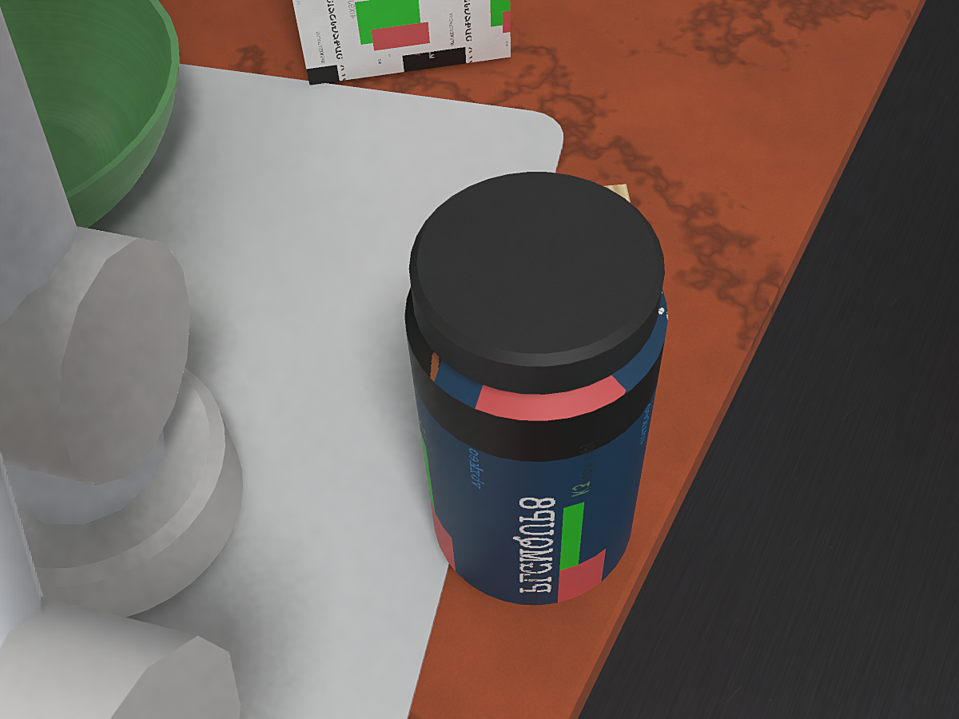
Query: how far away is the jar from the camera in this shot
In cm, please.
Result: 24.3 centimeters
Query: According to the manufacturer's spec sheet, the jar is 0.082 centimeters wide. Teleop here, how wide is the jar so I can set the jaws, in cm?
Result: It looks closer to 6 centimeters, so I'd double-check that 0.082 centimeters.
